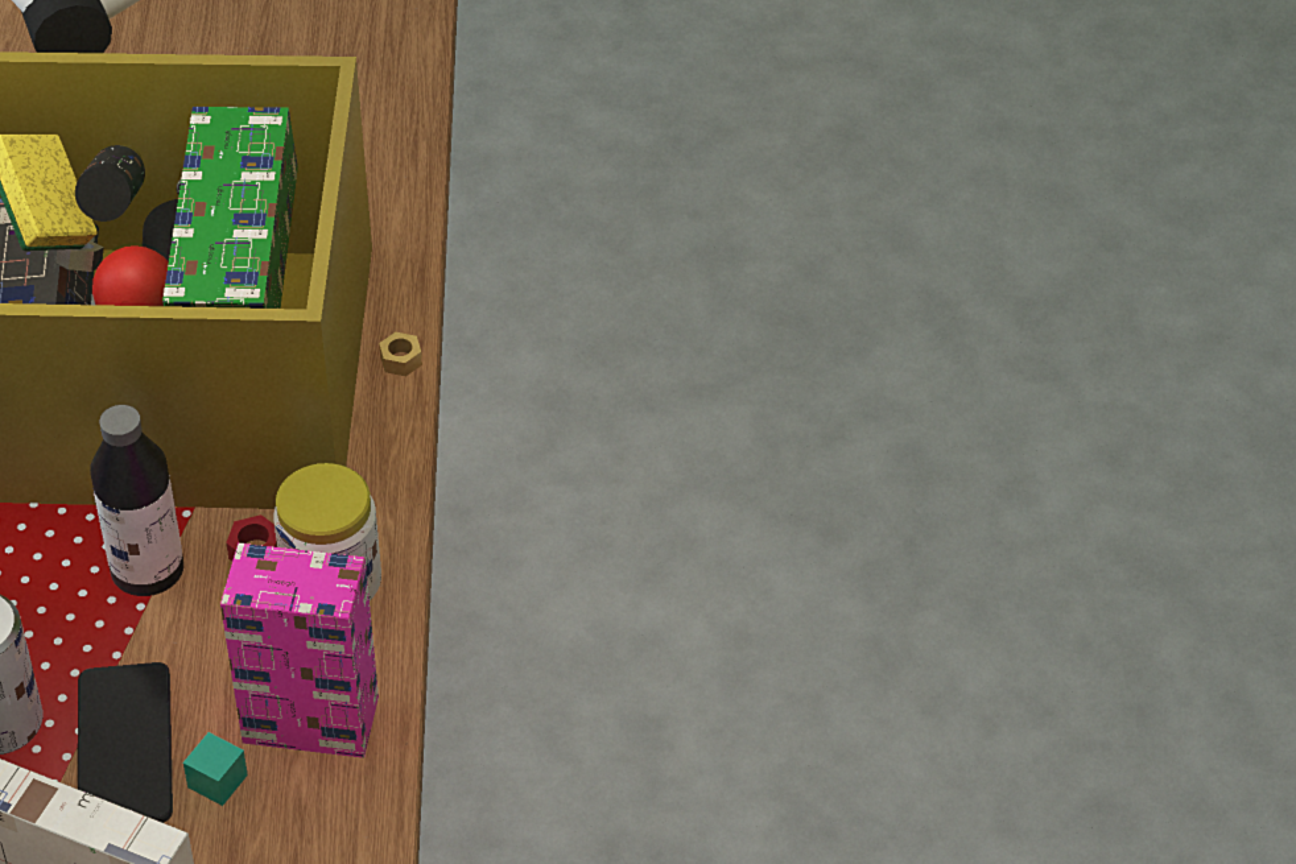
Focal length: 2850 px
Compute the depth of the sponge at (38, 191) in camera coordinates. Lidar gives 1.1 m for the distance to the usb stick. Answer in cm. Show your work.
True span ≈ 10.1 cm
Endpoints: (17, 135), (62, 249)
Span in the image = sqrt((62 - 17)^2 + (249 - 135)^2) = 123 px
Depth = focal length * true span / span in the image = 2850 * 10.1 / 123 = 234.0 cm
